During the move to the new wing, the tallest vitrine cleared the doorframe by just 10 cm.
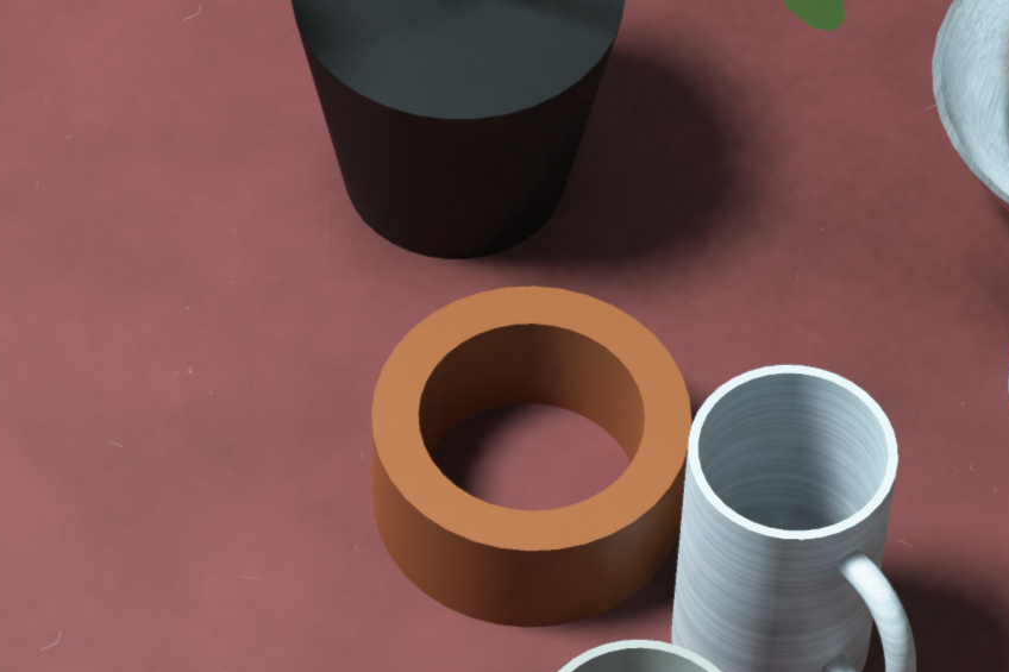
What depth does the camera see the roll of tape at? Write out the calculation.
Physical size: about 10.5 cm
Opposite edges: (373, 457), (687, 457)
Size in pixels = 687 - 373 = 314 px
Focal length: about 4800 px
Depth = focal length * physical size / size in pixels = 4800 * 10.5 / 314 = 160.5 cm
